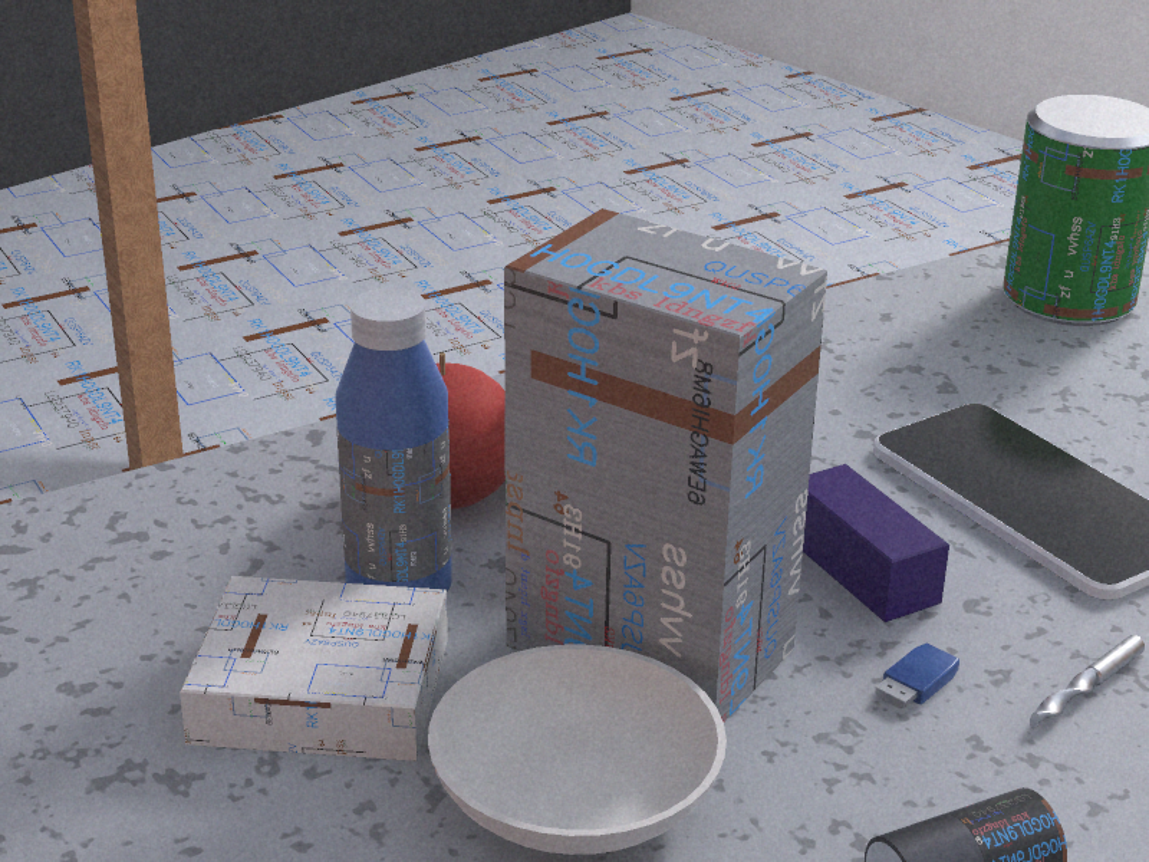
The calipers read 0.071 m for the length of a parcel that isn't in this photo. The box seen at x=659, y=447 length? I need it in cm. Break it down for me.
Depth ~ 71.8 cm
Edges: (631, 651), (669, 228)
Span in pixels = sqrt((669 - 631)**2 + (651 - 228)**2) = 425 px
Focal length ~ 1870 px
True span = depth * span in pixels / focal length = 71.8 * 425 / 1870 = 16.3 cm
